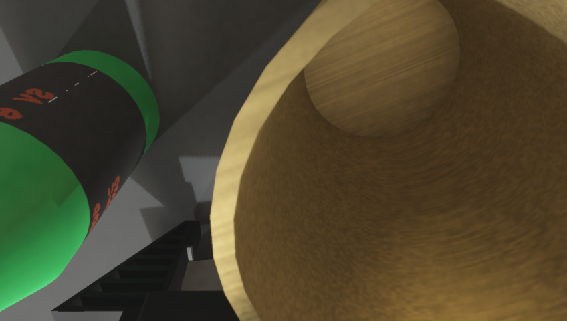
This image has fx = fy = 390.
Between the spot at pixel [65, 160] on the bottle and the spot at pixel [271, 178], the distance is 4.7 centimetres.
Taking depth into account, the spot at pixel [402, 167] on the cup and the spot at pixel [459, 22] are 4.7 centimetres apart.
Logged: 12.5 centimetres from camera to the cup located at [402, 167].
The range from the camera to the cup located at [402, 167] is 12.5 centimetres.
